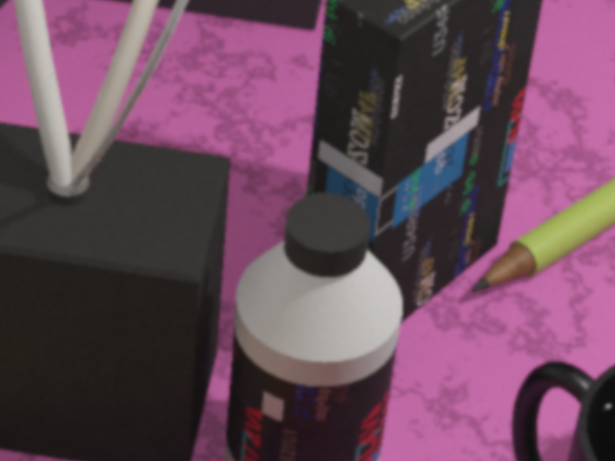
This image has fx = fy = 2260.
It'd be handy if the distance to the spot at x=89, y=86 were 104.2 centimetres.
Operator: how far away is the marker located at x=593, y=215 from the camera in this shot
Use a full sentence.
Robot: Along the camera's viewing axis, the marker located at x=593, y=215 is 97.9 centimetres out.
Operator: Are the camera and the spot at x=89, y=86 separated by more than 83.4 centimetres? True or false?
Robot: true
